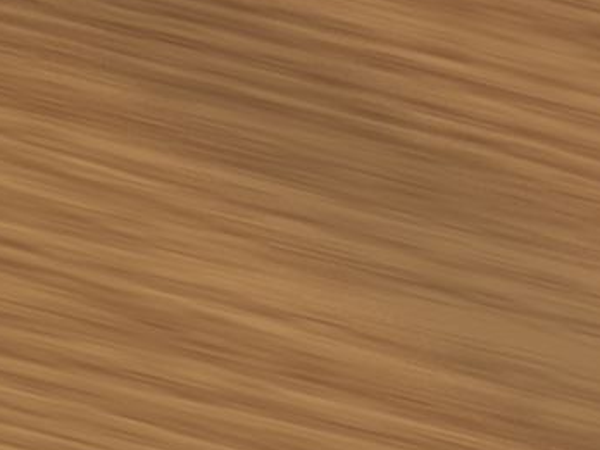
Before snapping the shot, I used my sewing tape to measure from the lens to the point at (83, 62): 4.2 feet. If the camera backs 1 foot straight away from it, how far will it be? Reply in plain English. It works out to 5.2 feet.
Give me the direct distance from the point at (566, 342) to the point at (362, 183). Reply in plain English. I get 0.2 feet.
